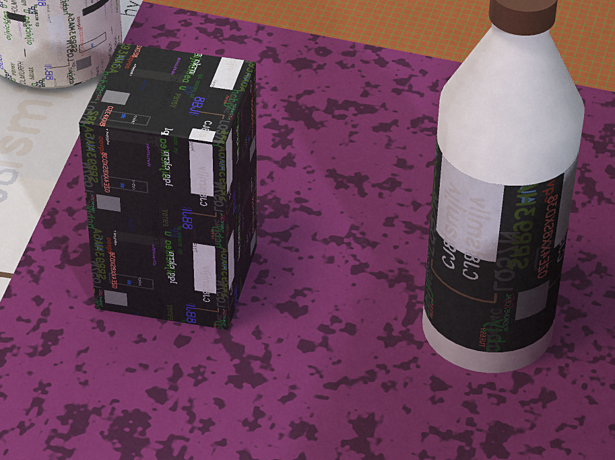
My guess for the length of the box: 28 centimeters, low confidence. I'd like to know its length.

Somewhere around 14.1 centimeters.

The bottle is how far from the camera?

I'd estimate 82.6 centimeters.

